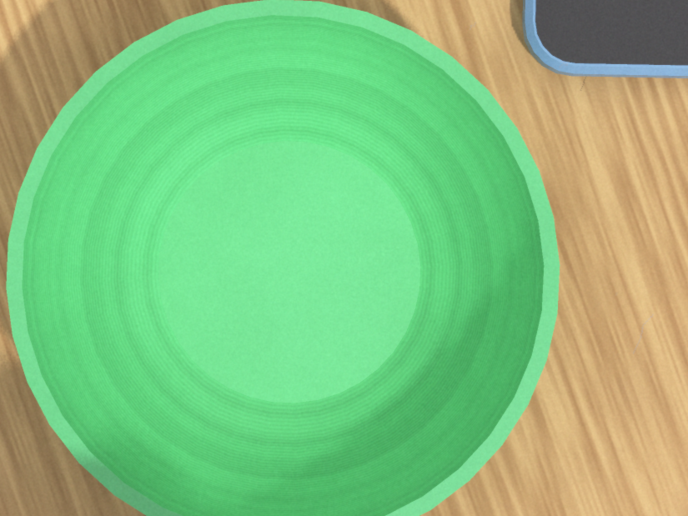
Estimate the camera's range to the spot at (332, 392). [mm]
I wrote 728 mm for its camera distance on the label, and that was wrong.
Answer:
about 337 mm
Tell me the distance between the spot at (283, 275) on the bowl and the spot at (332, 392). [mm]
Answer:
about 26 mm
